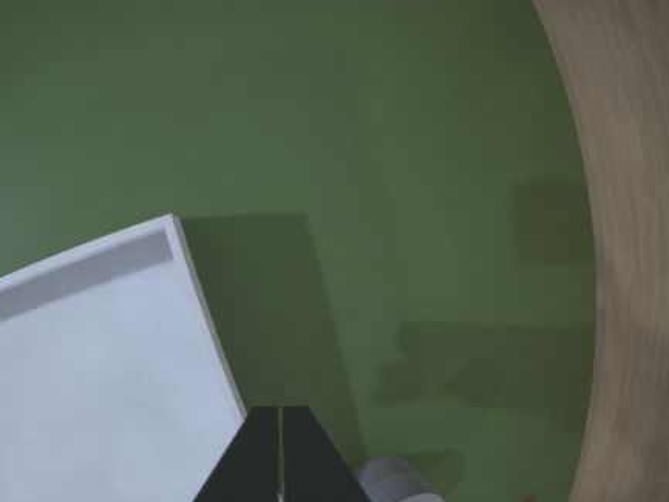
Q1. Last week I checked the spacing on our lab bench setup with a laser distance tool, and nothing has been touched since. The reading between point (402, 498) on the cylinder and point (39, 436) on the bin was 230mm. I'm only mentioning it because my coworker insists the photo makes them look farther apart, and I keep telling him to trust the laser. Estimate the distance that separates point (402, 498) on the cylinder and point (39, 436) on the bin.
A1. 230mm.

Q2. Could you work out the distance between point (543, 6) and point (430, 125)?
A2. 384mm.

